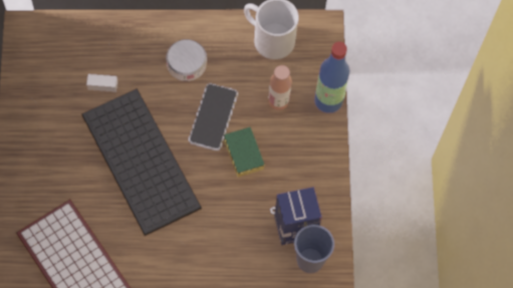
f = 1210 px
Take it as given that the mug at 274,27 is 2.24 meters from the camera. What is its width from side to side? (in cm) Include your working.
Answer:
Depth = 224.0 cm (your figure)
Edges: (255, 34), (298, 20)
Span in the image = √((298 − 255)² + (34 − 20)²) = 45 px
True span = depth × span in the image / focal length = 224.0 × 45 / 1210 = 8.3 cm
